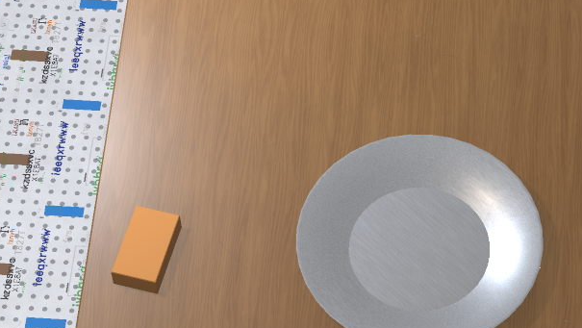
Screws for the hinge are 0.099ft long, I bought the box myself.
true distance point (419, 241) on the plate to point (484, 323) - 0.4ft
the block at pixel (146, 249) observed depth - 7.7ft
